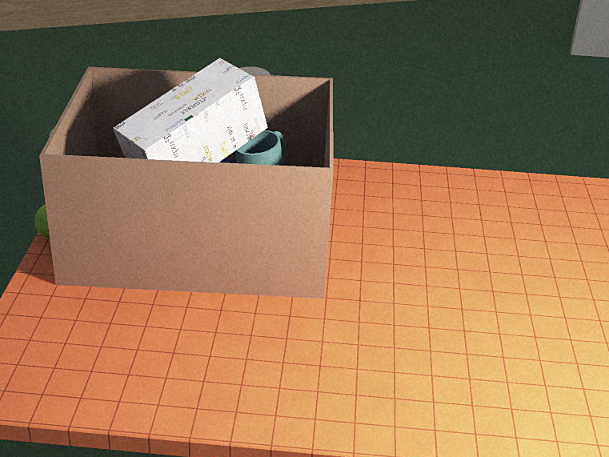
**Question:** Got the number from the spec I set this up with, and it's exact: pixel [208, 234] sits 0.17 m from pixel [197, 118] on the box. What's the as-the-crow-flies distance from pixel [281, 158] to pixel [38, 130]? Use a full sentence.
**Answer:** A string stretched from pixel [281, 158] to pixel [38, 130] would measure 2.21 m.

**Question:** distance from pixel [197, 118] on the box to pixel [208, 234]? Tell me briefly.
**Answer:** Straight-line distance, pixel [197, 118] on the box to pixel [208, 234]: 0.17 m.

